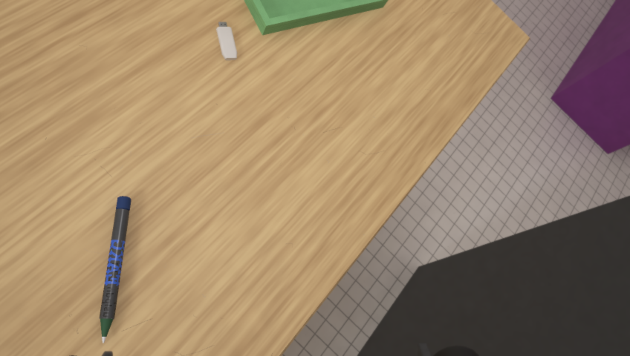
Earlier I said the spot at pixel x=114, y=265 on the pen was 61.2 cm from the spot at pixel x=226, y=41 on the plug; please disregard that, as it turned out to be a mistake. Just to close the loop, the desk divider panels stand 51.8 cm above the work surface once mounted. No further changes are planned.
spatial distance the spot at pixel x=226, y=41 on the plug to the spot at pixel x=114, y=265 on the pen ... 23.2 cm.
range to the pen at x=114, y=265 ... 35.6 cm.
